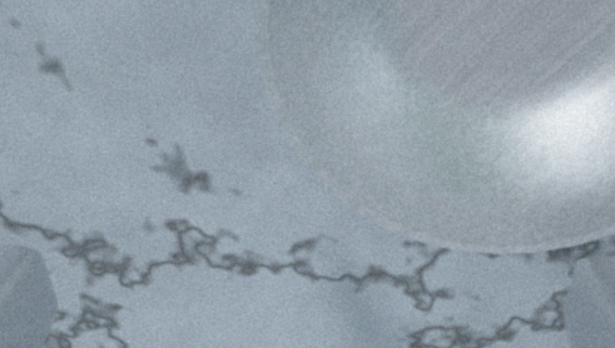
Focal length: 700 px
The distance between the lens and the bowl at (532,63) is 20.7 cm.
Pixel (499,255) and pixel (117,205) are 14.2 cm apart.
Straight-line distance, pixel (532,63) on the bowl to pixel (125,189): 14.4 cm.
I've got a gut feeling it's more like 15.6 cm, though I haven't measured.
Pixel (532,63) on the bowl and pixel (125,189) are 14.4 cm apart.
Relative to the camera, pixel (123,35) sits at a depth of 21.8 cm.
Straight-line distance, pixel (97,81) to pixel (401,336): 15.4 cm.
